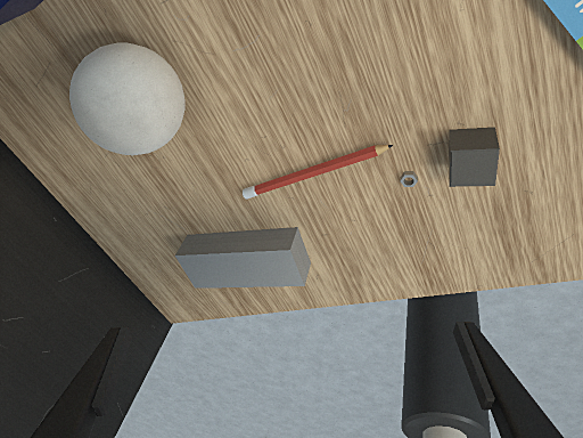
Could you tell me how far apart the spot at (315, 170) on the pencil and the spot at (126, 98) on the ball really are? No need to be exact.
13 cm
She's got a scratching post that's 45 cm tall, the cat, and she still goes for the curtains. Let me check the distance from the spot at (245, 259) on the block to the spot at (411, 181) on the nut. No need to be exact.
14 cm
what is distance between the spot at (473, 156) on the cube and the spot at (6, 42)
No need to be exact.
31 cm
